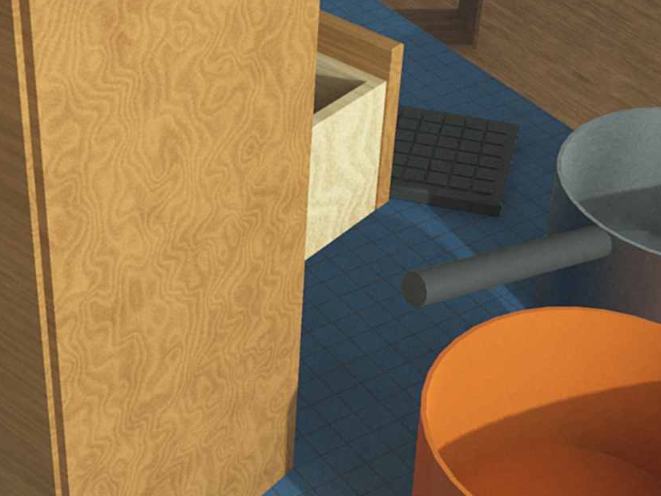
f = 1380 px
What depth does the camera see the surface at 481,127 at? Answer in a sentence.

The camera is 1.197 m from the surface at 481,127.

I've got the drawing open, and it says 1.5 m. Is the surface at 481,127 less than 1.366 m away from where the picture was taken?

Nope

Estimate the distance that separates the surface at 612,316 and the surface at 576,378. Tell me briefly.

0.068 m

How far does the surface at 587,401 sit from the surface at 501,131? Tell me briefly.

0.464 m

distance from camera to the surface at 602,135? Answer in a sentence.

The depth is 1.298 m.

